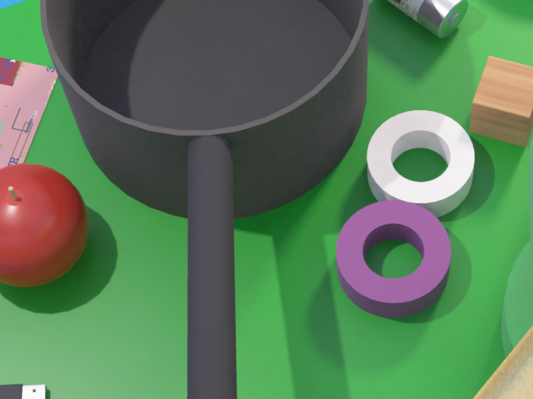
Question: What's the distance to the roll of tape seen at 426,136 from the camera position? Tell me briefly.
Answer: 89 centimetres from the camera.

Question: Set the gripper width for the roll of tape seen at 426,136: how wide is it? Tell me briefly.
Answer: Probably around 6 centimetres.

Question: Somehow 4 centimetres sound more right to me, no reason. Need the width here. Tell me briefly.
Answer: Probably around 6 centimetres.

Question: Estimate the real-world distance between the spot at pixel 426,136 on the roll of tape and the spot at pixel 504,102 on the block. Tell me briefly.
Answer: Somewhere around 5 centimetres.

